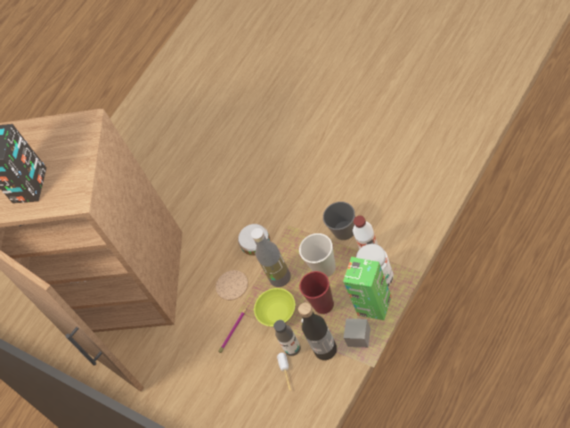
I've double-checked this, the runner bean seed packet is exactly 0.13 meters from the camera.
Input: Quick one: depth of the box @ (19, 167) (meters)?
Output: 2.3
